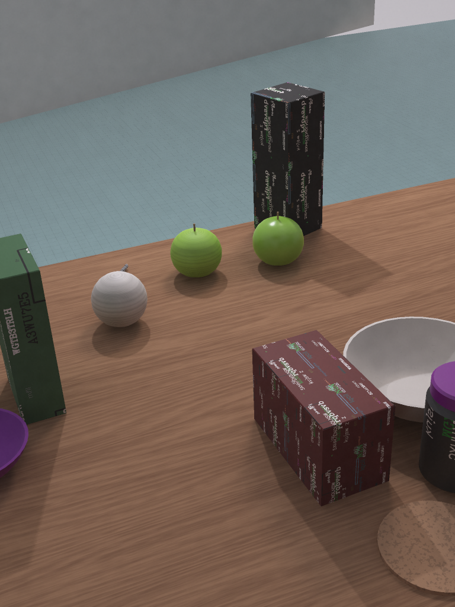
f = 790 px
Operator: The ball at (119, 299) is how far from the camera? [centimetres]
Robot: 88 cm.
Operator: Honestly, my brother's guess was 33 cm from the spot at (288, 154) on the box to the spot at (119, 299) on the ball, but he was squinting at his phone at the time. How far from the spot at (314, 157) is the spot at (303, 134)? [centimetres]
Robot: 4 cm.
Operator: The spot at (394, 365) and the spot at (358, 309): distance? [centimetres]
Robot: 13 cm.
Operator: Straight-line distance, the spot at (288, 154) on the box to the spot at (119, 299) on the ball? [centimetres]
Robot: 31 cm.
